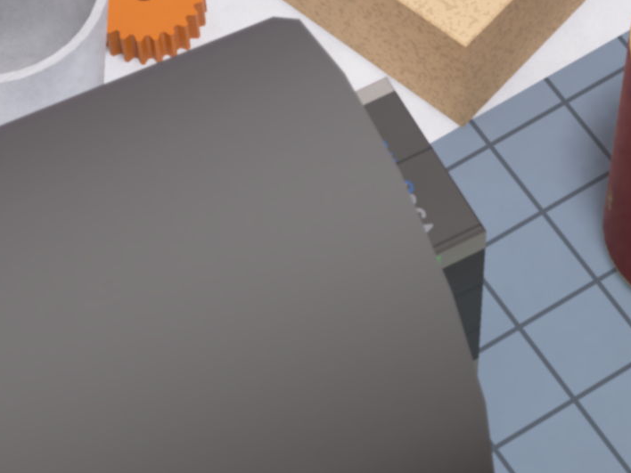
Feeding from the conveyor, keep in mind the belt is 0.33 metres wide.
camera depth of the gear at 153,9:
0.857 metres.
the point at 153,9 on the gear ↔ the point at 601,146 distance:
0.162 metres.
